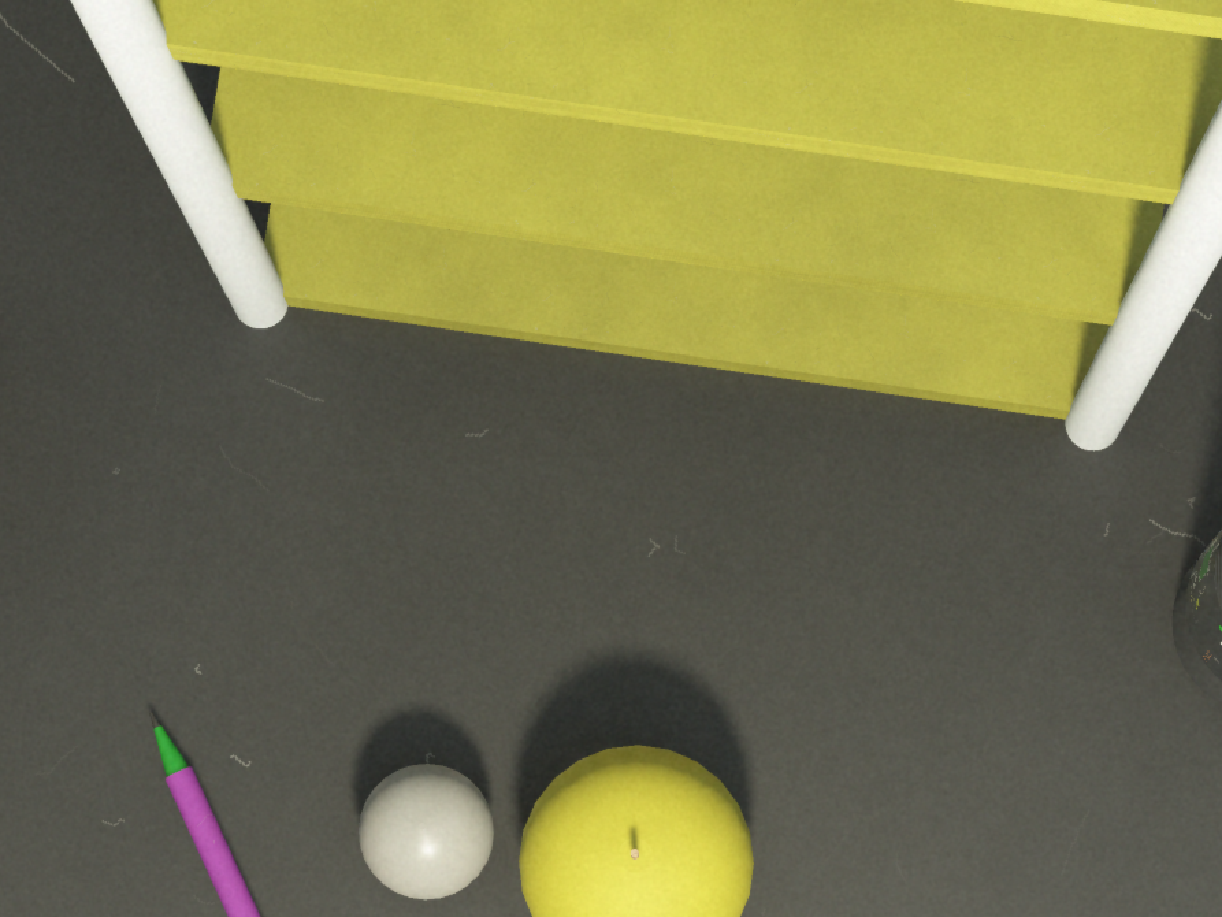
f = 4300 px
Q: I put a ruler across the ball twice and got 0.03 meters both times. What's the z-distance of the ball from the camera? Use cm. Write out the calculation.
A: Real size: about 3.0 cm, as given
Endpoints: (379, 879), (473, 785)
Size in the image = sqrt((473 - 379)^2 + (879 - 785)^2) = 133 px
Distance = focal length * real size / size in the image = 4300 * 3.0 / 133 = 97.0 cm
